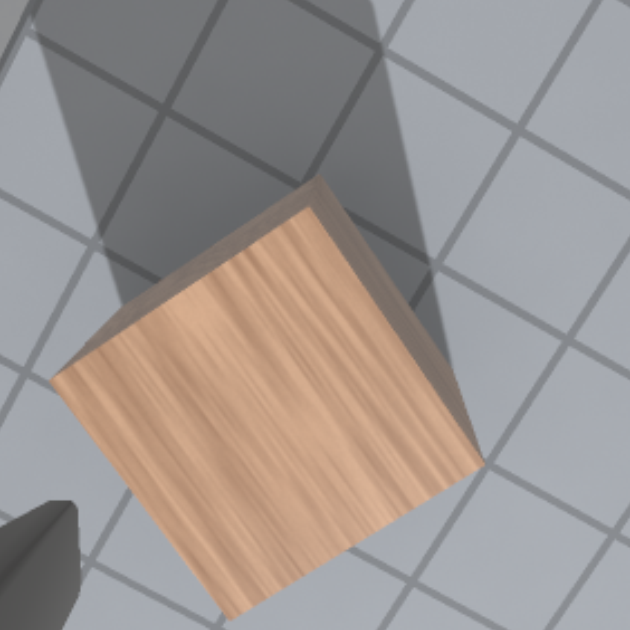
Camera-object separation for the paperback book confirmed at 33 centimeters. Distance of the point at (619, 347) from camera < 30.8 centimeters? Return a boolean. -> True
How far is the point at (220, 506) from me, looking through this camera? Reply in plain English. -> It's roughly 16.8 centimeters from the lens.
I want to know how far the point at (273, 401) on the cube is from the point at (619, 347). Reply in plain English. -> Looks like 9 centimeters.
